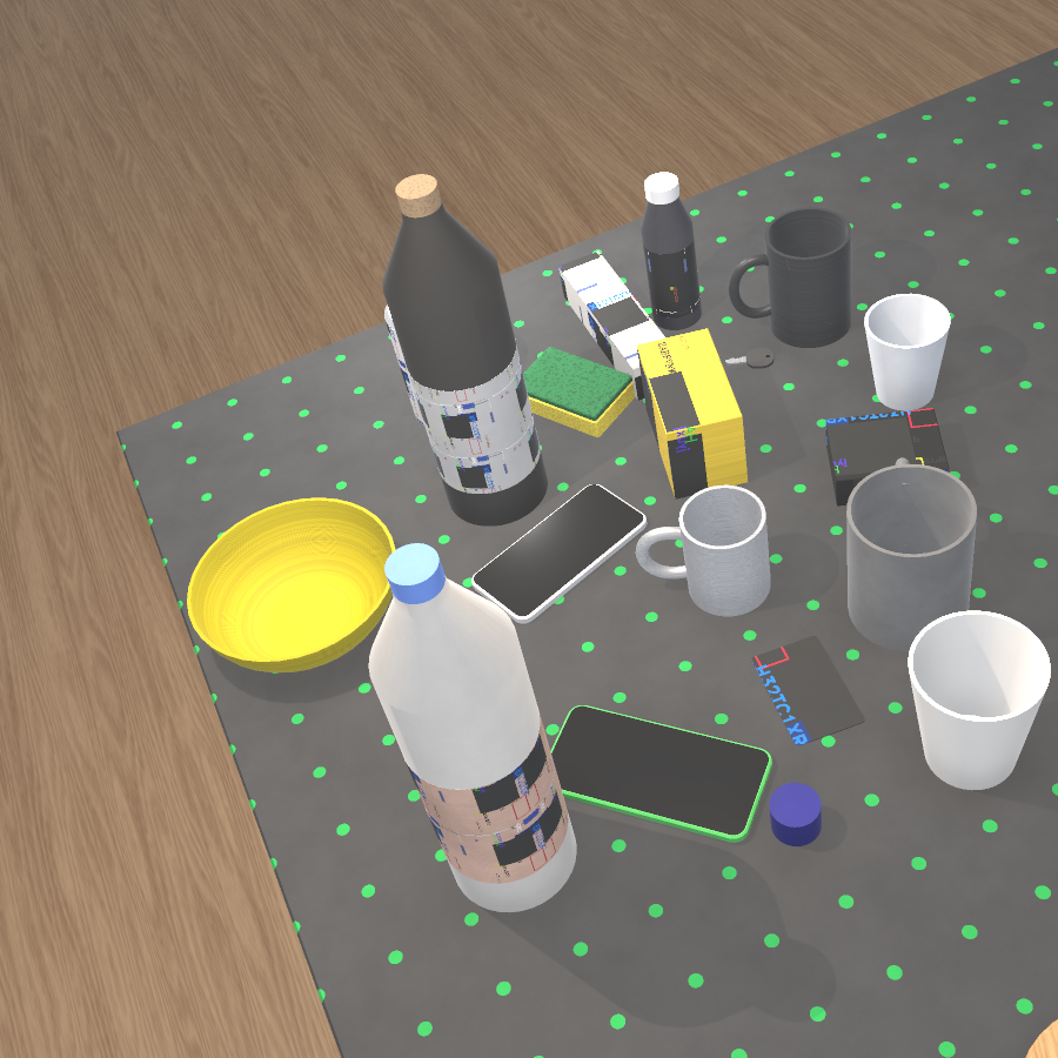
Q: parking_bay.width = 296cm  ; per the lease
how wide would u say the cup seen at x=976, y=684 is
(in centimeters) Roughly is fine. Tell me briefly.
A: Roughly 9cm.
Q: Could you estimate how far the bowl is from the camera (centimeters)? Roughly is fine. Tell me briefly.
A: It's roughly 120cm from the lens.
